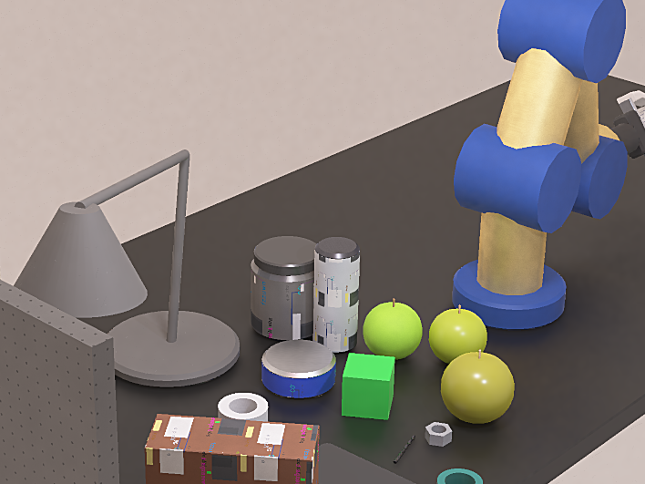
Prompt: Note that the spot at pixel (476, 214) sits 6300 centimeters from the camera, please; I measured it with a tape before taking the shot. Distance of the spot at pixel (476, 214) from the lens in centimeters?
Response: That 6300 centimeters doesn't fit this picture. I'd estimate 233 centimeters.

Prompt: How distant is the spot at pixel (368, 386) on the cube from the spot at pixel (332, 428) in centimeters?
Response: 6 centimeters.

